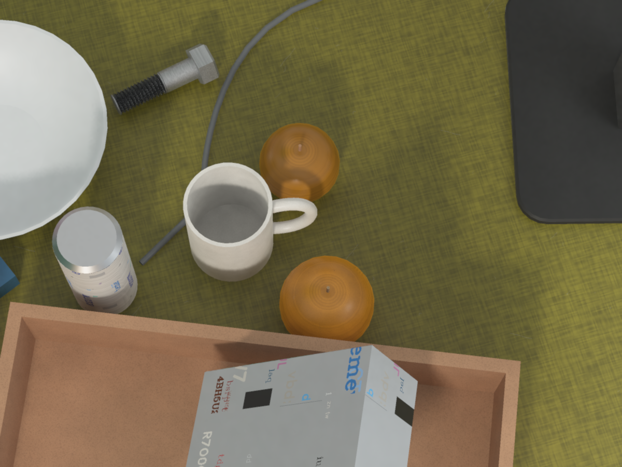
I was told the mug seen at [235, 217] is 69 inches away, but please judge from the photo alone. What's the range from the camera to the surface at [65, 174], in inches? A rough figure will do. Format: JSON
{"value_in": 52}
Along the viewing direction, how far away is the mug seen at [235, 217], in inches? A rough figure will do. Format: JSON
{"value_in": 52}
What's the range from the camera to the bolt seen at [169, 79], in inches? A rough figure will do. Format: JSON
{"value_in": 52}
